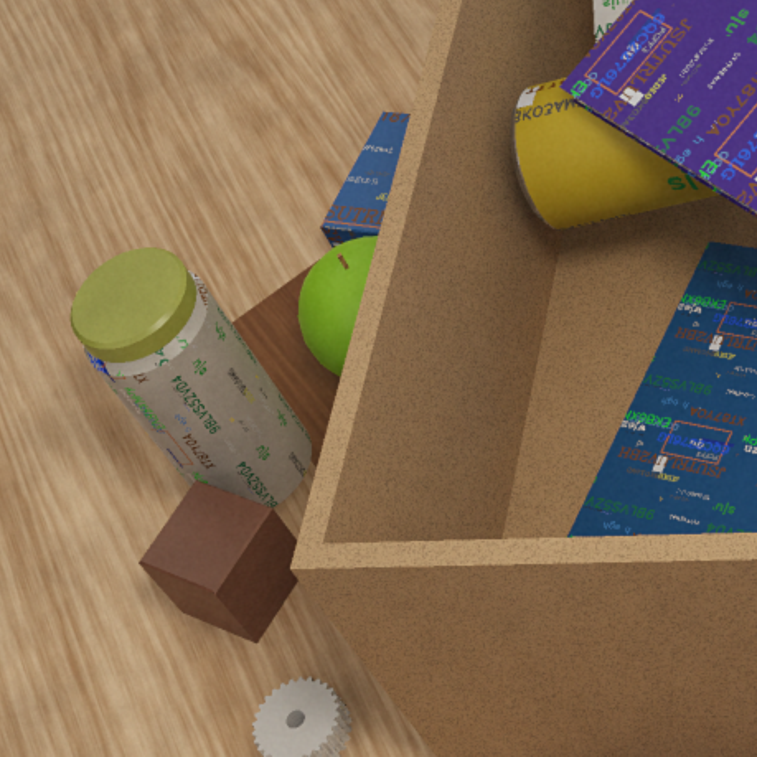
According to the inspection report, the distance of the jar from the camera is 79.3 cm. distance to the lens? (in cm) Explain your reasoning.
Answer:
Distance = 79.3 cm (your figure)
There's nothing to calculate: the depth is 79.3 cm.
